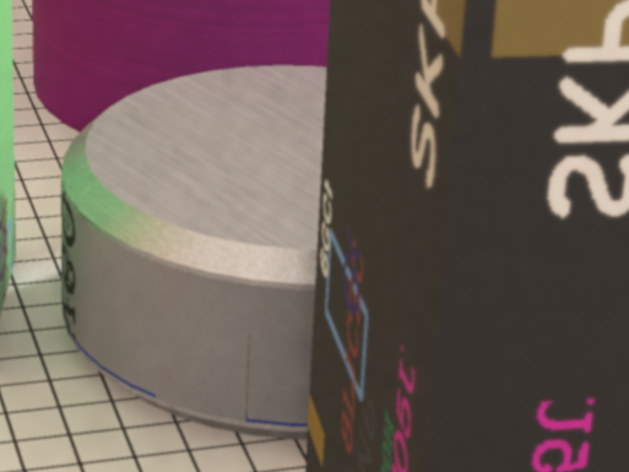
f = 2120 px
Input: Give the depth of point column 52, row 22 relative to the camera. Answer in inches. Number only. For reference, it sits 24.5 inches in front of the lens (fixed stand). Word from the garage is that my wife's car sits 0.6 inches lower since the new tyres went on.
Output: 24.5
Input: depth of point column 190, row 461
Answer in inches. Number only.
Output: 18.5
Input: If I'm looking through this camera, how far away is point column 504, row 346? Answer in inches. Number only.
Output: 13.4
